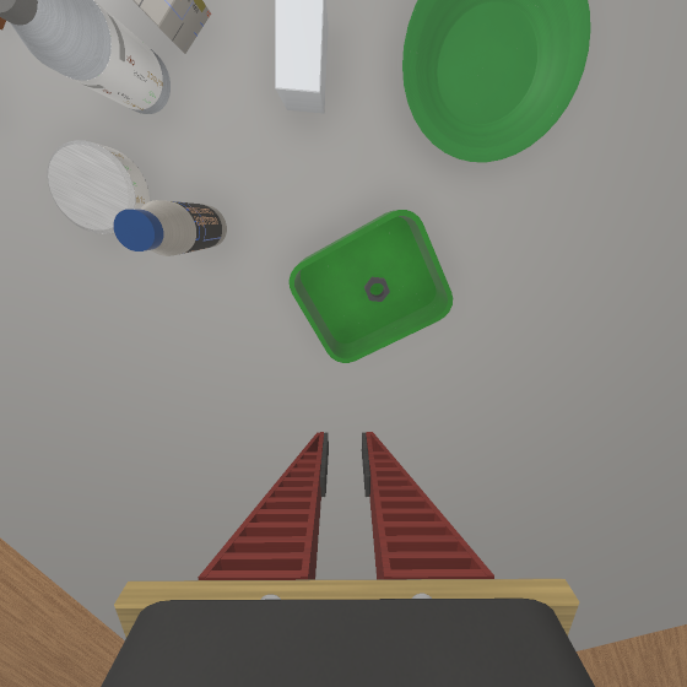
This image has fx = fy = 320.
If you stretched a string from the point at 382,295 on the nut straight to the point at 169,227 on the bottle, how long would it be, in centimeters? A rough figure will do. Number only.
22

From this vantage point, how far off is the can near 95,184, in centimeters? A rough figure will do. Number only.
32

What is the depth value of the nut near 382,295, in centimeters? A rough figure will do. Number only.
38

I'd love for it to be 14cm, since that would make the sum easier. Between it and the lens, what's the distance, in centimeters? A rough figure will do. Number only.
38

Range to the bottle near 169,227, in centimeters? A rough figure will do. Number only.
26

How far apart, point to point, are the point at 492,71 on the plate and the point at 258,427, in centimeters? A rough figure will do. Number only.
49

